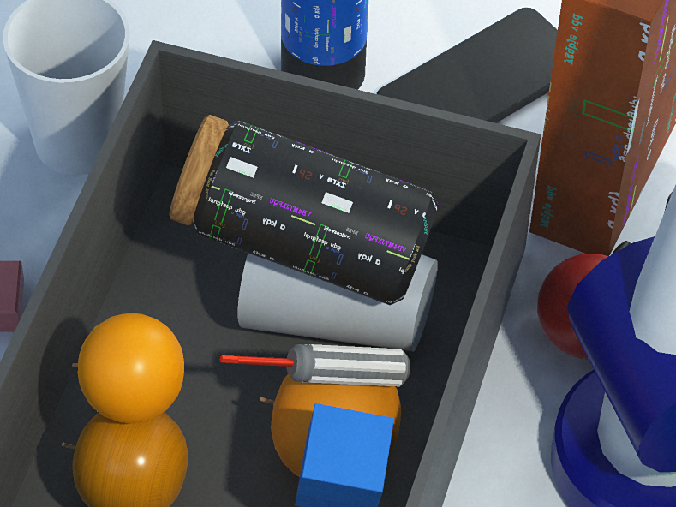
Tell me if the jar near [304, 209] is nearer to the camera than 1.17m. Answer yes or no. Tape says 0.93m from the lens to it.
Yes
